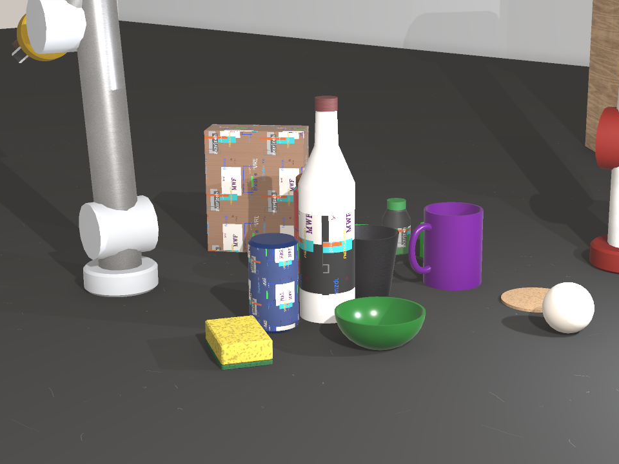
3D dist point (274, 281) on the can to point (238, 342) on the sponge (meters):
0.13
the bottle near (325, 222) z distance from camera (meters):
1.54
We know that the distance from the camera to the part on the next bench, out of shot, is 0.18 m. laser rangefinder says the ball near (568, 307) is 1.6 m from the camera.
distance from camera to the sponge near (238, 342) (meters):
1.51
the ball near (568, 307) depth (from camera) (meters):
1.6
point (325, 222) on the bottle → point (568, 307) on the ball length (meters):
0.36
